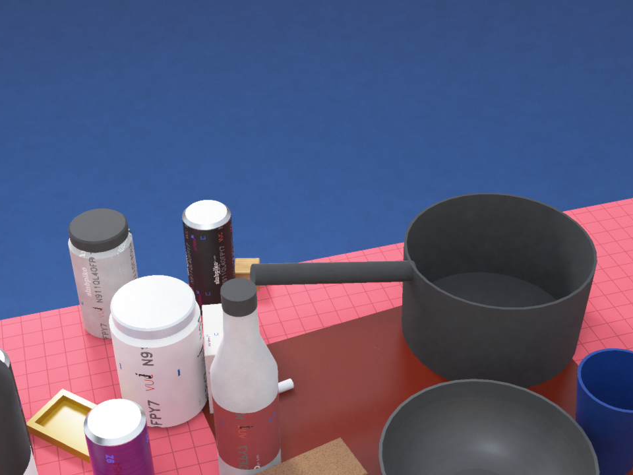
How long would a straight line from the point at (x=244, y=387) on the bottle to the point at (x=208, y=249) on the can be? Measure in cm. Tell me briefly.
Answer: Looks like 25.8 cm.
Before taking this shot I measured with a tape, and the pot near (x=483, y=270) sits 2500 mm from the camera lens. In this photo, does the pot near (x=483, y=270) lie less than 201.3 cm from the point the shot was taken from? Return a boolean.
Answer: false
